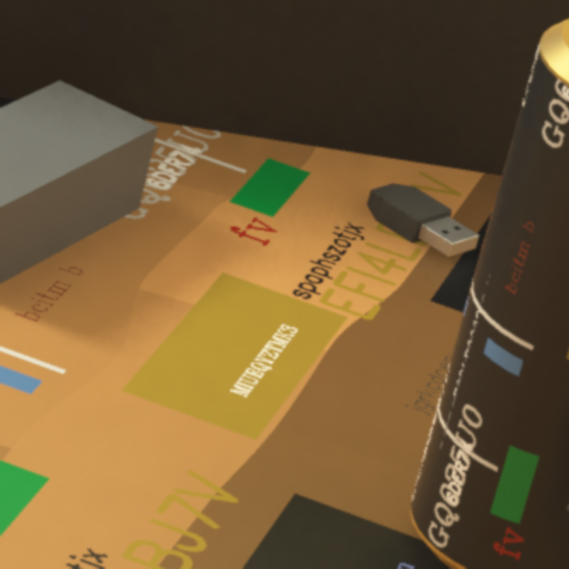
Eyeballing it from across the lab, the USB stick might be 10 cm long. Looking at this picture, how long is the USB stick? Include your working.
Distance ≈ 95.7 cm
Opposite edges: (372, 190), (469, 249)
Size in pixels = √((469 - 372)² + (249 - 190)²) = 114 px
Focal length ≈ 3380 px
Actual size = distance · size in pixels / focal length = 95.7 · 114 / 3380 = 3.2 cm
